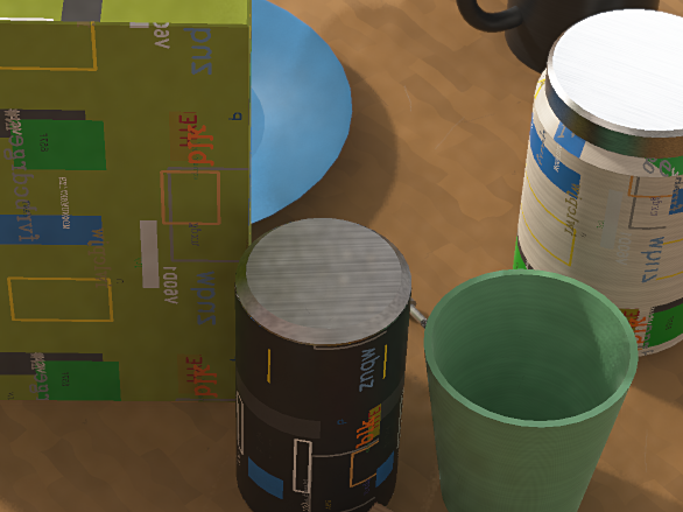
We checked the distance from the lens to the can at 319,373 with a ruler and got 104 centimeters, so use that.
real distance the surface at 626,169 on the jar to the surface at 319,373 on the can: 21.4 centimeters.
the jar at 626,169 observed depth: 112.9 centimeters.
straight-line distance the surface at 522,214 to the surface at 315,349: 23.7 centimeters.
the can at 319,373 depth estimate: 104 centimeters.
